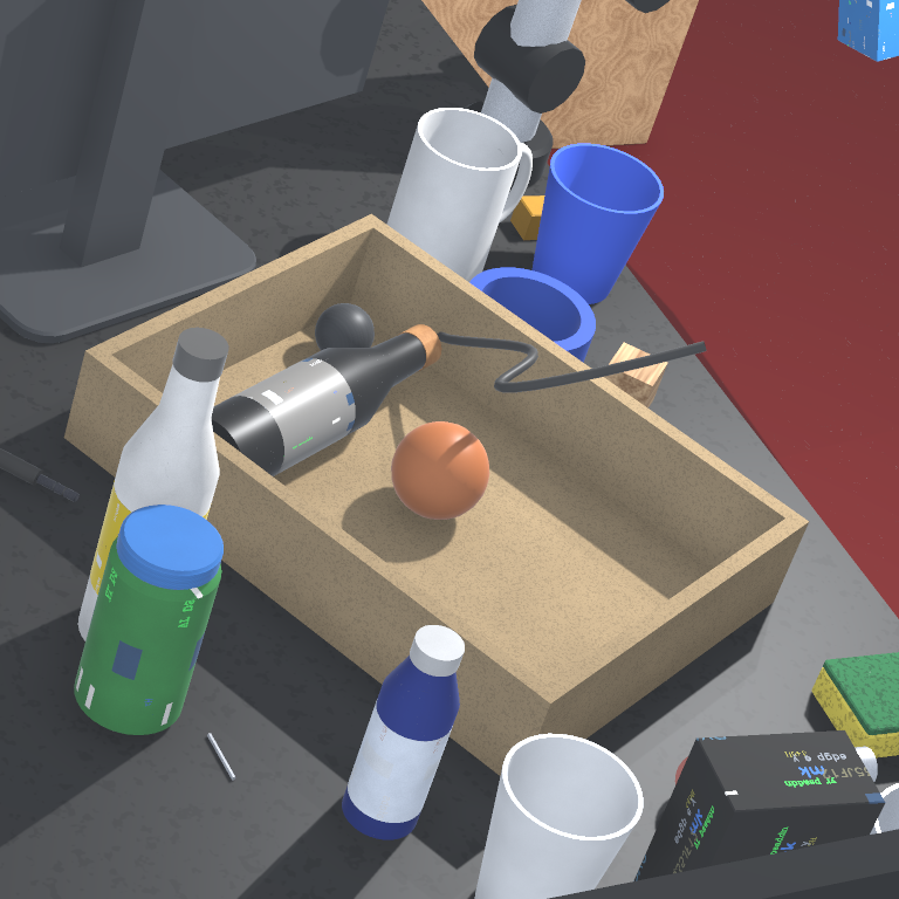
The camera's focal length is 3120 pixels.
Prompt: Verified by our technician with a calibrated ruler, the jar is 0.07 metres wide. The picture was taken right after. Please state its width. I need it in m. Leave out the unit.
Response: 0.07

